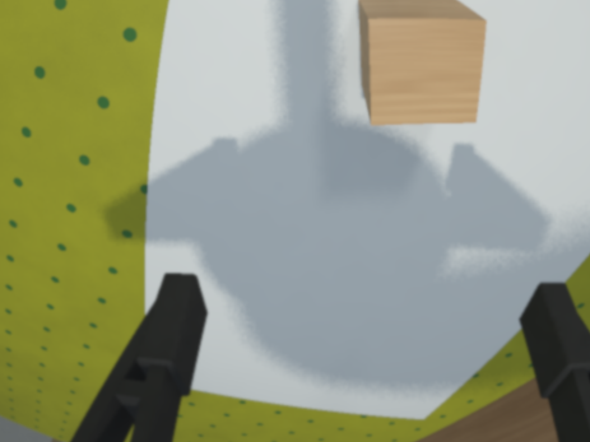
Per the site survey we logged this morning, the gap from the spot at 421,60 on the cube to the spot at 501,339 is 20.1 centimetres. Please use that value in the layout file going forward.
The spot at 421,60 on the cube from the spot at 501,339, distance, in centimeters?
20.1 cm

